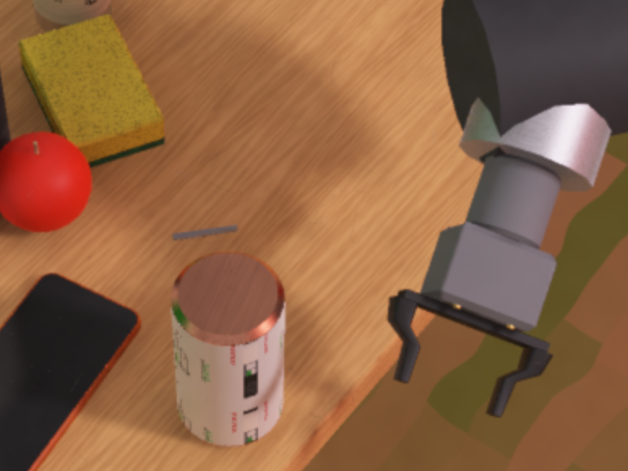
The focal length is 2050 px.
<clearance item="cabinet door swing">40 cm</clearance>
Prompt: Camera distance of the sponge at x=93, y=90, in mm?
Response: 1387

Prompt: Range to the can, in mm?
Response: 1170

